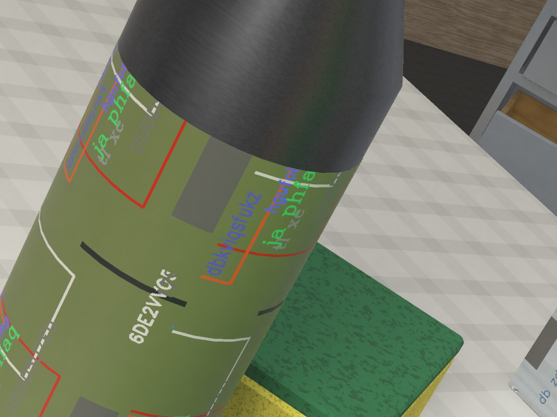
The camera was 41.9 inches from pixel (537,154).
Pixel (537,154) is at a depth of 41.9 inches.
